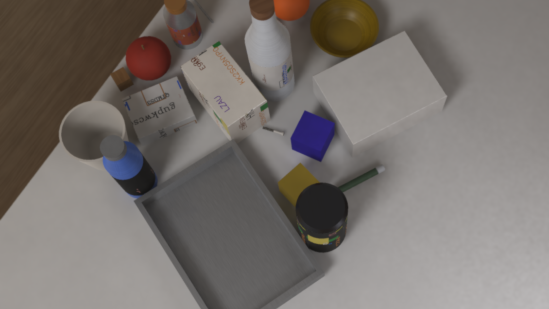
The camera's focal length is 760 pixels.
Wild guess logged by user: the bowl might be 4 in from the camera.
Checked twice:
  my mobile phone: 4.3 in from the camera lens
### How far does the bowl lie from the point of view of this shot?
45.7 in

